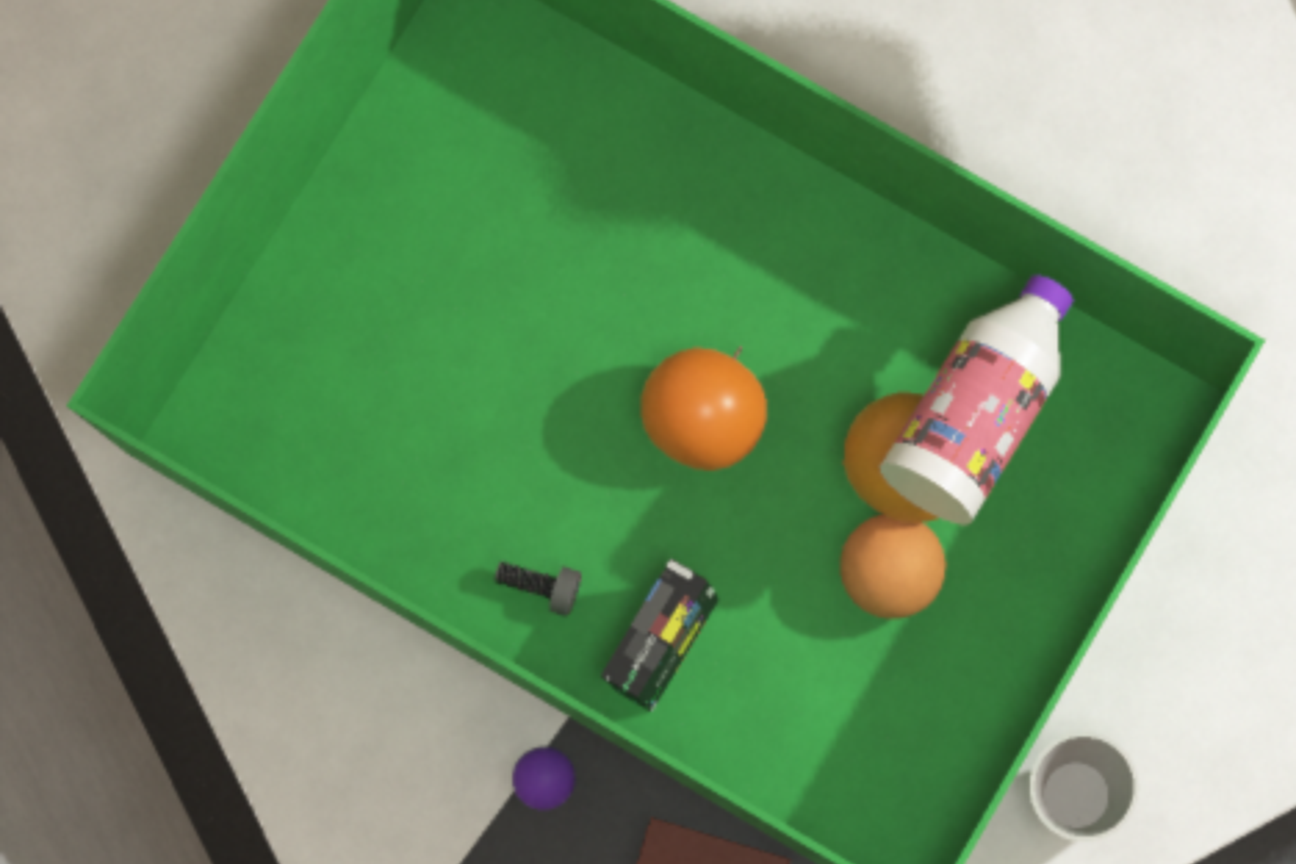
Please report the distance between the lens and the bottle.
201 cm
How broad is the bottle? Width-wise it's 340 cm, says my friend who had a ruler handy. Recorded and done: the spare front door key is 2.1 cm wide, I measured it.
340 cm can't be right. It looks like about 6 cm.
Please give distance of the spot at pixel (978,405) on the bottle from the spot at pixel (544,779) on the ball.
37 cm
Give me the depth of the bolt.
214 cm
